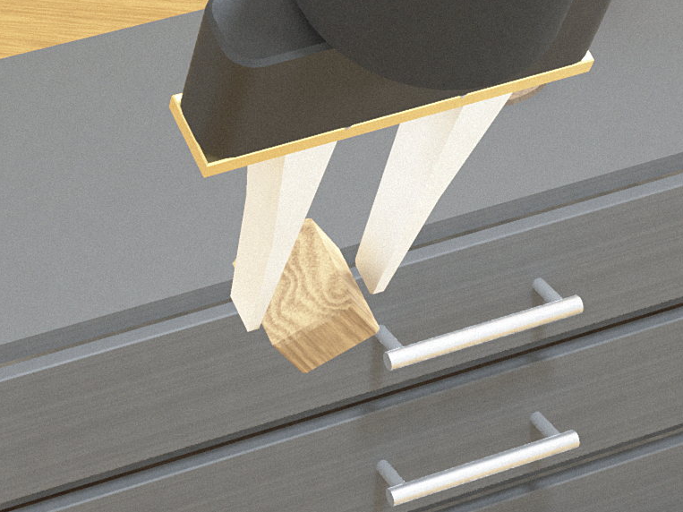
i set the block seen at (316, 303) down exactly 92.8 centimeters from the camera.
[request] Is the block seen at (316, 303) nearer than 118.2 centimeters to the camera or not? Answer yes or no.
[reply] yes
